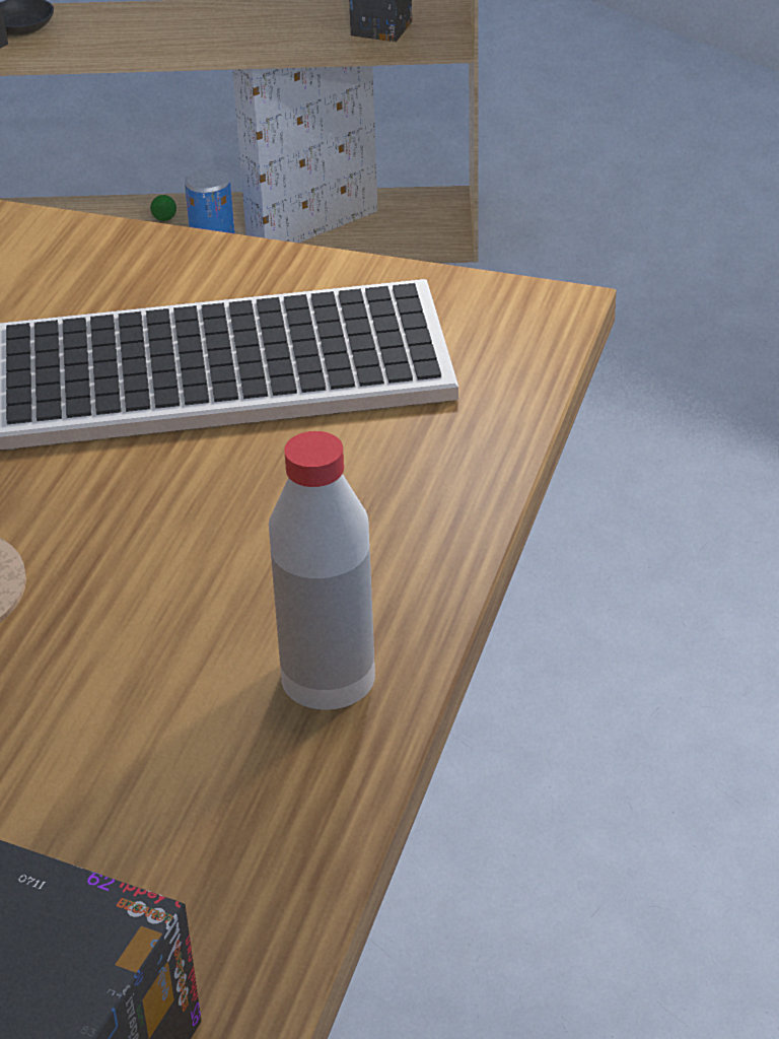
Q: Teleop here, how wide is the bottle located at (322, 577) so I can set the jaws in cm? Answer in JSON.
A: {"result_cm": 5.1}
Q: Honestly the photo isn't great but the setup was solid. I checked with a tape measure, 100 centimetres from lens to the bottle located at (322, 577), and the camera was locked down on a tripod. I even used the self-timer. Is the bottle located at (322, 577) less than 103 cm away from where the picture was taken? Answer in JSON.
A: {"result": true}
